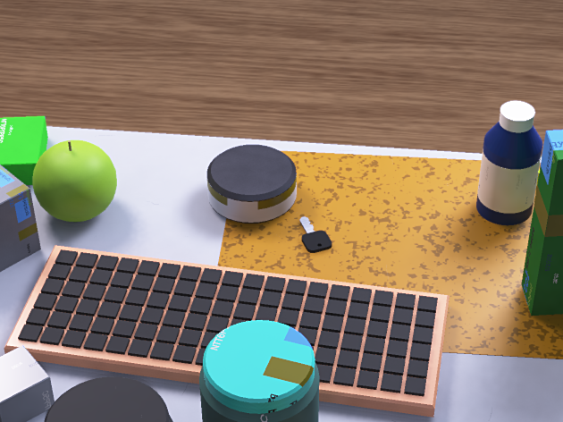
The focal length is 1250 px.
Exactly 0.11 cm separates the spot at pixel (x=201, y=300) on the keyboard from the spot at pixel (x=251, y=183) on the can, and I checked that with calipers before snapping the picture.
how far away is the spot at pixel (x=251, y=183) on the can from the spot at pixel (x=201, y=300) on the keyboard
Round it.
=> That 0.11 cm doesn't fit this picture. I'd estimate 14 cm.
